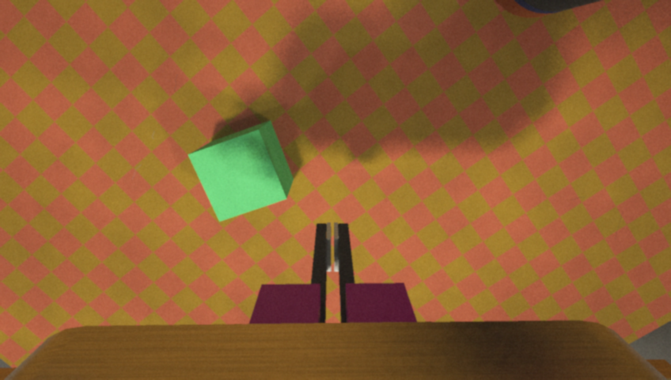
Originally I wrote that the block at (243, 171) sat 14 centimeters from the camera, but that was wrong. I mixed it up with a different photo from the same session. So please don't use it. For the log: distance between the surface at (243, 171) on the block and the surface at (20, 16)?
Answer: about 13.6 centimeters
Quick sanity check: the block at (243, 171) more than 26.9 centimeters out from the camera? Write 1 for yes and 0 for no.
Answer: 0
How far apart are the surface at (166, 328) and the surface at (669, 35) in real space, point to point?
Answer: about 25.6 centimeters
